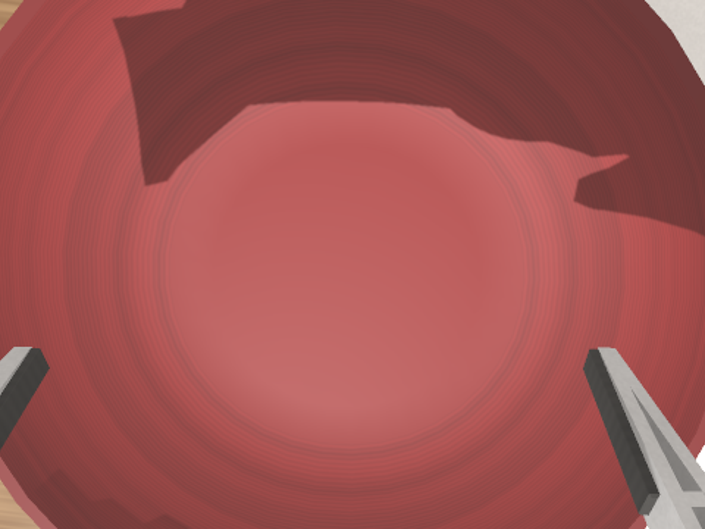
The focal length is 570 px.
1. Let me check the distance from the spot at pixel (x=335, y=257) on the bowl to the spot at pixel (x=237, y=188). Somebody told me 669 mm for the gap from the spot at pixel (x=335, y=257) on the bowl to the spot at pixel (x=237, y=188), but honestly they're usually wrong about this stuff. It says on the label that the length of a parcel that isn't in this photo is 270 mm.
30 mm
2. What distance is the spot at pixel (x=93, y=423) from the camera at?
141 mm
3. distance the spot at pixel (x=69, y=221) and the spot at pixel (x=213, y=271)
34 mm
